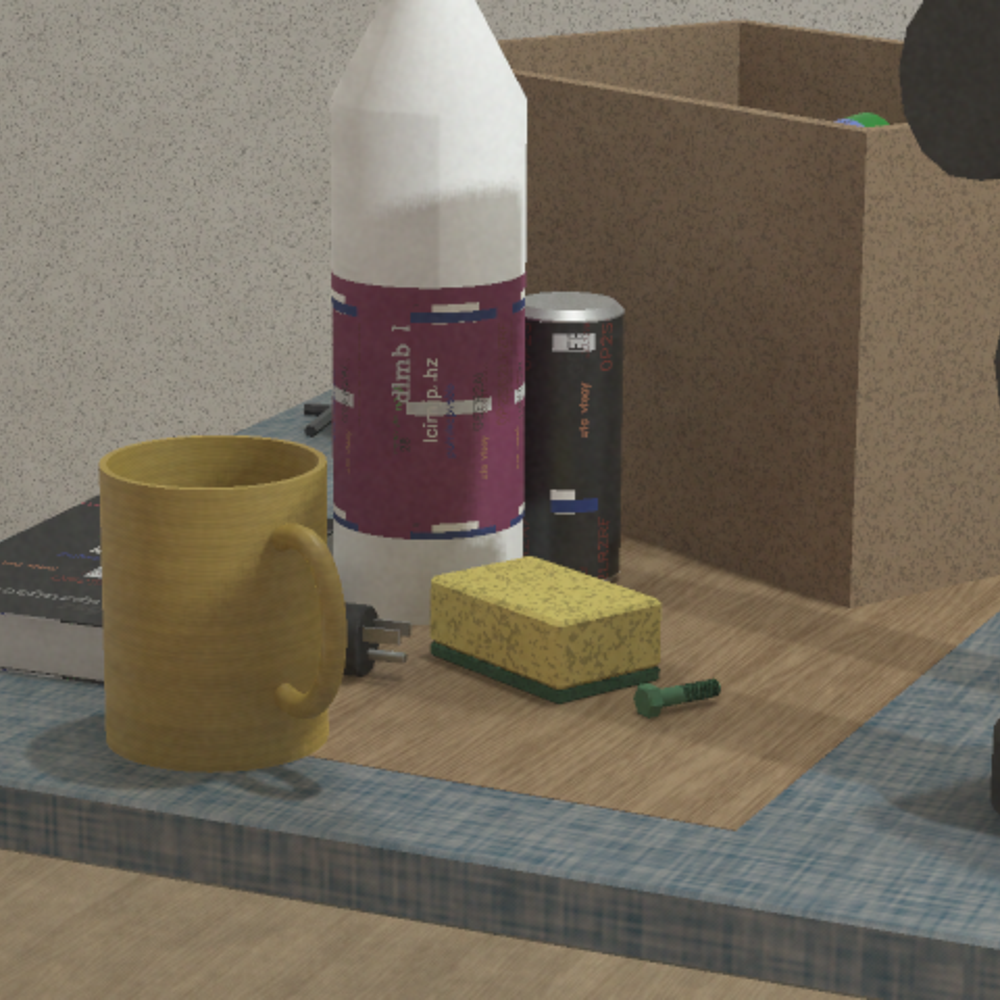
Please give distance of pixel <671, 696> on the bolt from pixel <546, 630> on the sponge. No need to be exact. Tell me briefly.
About 6 cm apart.
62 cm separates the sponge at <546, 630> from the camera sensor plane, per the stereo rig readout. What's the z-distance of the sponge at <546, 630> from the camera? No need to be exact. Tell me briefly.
62 cm.
